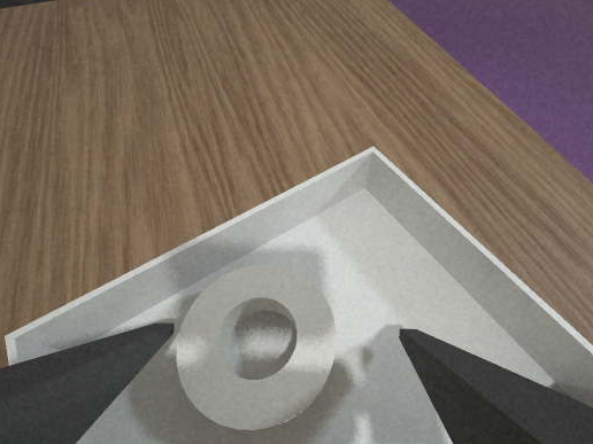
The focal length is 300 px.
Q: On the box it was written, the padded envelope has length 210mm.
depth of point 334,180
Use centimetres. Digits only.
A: 15.9
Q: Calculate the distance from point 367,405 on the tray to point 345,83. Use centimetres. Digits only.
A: 22.8
